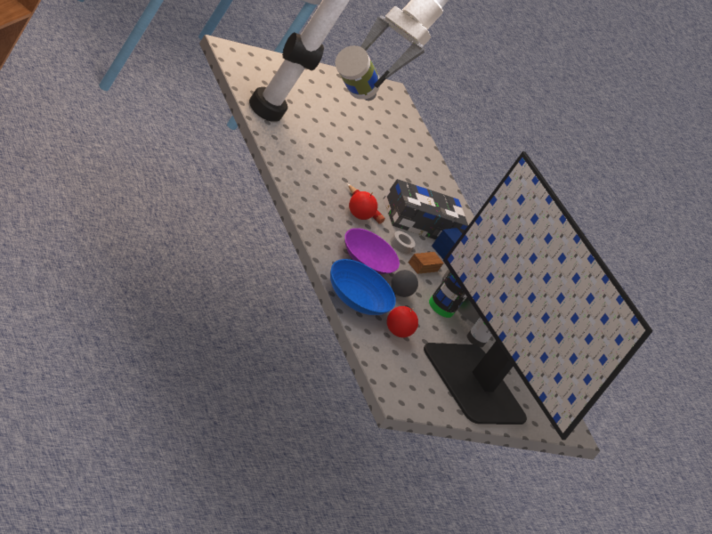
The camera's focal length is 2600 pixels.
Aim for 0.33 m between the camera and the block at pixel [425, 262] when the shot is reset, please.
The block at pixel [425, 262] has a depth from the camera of 5.52 m.
